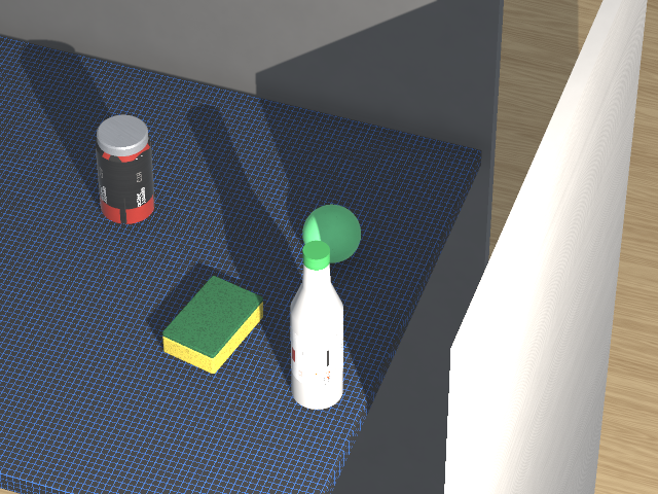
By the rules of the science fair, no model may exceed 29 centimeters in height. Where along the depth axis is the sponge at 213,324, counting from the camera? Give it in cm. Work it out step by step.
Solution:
Actual span ≈ 7.8 cm
Endpoints: (188, 303), (237, 345)
Span in pixels = sqrt((237 - 188)^2 + (345 - 303)^2) = 65 px
Focal length ≈ 2680 px
Distance from the camera = focal length * actual span / span in pixels = 2680 * 7.8 / 65 = 321.6 cm
